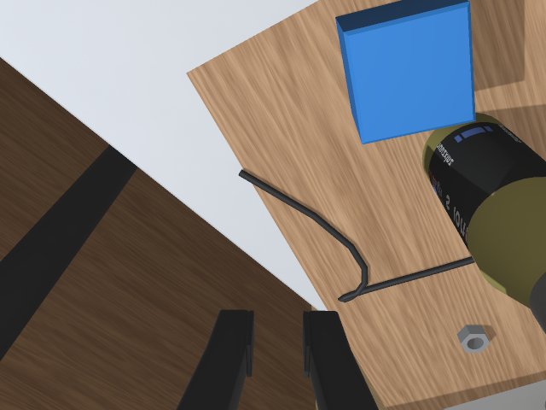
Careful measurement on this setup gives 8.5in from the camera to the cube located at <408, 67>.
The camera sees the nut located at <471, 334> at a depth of 13.7in.
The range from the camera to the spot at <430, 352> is 14.6in.
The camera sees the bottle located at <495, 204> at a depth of 7.9in.
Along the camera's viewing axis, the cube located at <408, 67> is 8.5in out.
